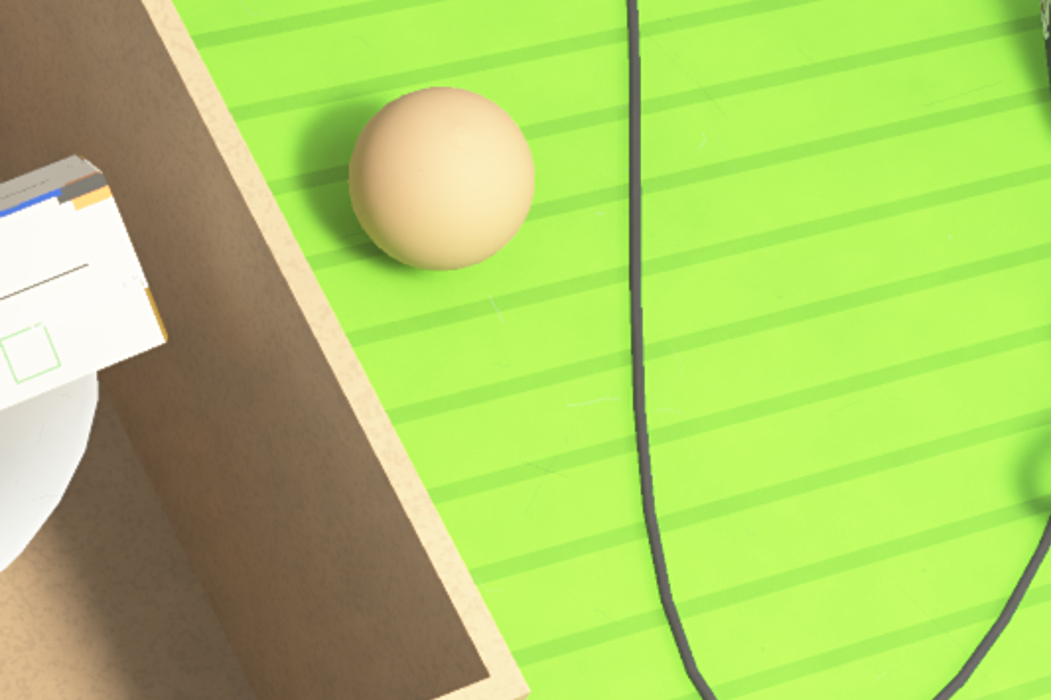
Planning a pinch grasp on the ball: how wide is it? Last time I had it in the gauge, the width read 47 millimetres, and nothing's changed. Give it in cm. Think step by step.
Real span = 4.7 cm (from the question)
No estimate is needed, so the answer is 4.7 cm.
